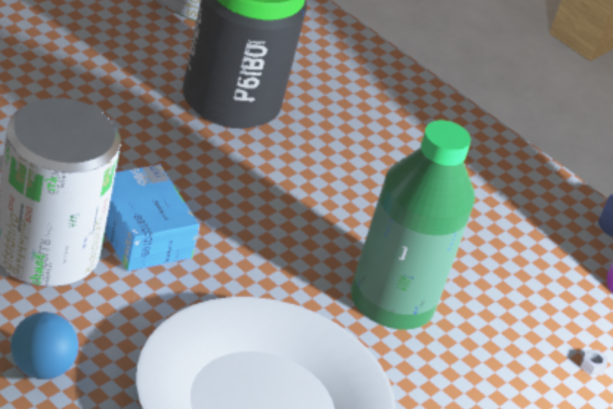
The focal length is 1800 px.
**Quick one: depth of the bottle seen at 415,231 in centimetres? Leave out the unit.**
118.5

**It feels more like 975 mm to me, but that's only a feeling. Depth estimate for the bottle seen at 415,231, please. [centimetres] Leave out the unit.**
118.5

